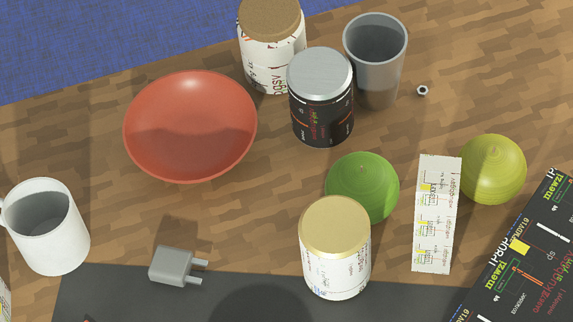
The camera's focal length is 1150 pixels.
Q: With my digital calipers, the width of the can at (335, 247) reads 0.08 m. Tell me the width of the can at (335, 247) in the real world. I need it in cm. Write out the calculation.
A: True size ≈ 8.0 cm (as stated)
Answer: 8.0 cm
